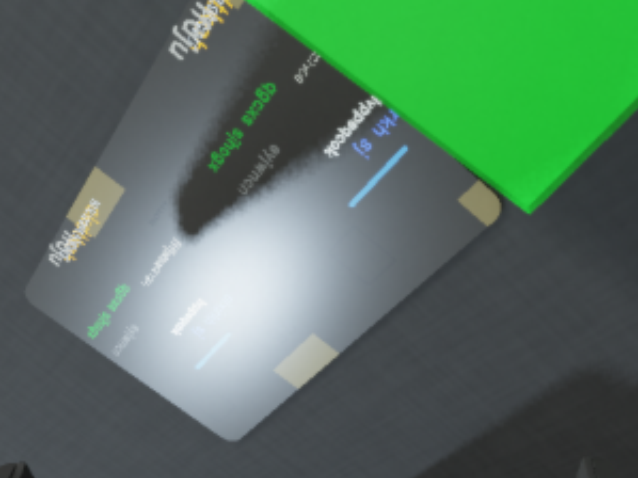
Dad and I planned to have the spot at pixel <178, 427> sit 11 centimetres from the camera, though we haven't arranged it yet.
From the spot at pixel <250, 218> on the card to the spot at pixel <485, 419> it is 5.8 centimetres.
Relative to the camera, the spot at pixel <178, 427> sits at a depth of 16.7 centimetres.
